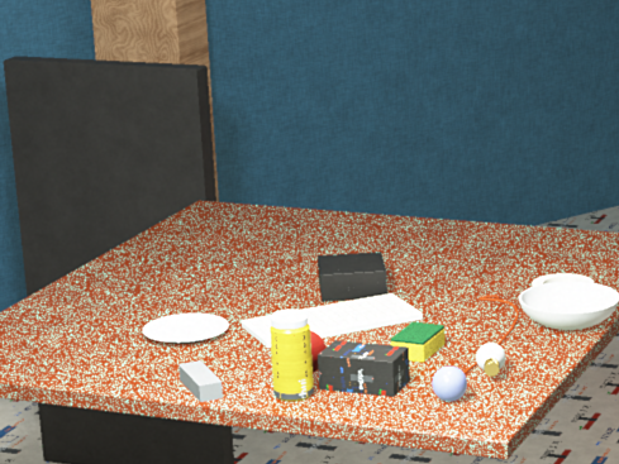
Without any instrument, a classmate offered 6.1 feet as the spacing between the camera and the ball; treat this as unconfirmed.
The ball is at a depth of 10.5 feet.
